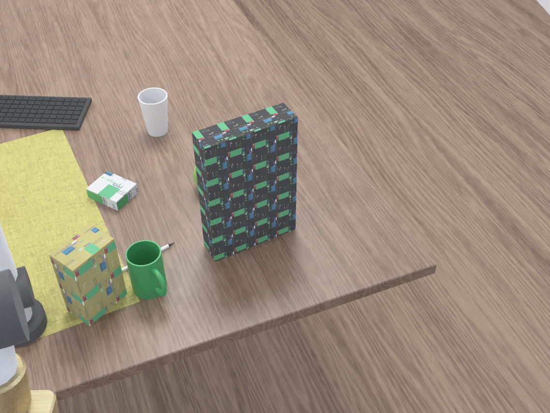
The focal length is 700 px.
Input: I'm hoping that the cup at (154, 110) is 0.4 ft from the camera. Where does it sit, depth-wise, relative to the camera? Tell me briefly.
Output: Close to 5.6 ft.
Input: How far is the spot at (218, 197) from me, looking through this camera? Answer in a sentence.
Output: The camera is 4.5 ft from the spot at (218, 197).
